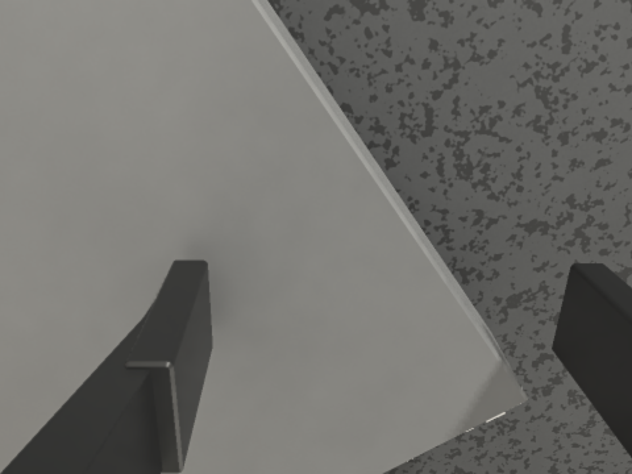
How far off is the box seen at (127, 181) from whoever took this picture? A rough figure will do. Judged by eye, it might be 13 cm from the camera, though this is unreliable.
Around 11 cm.
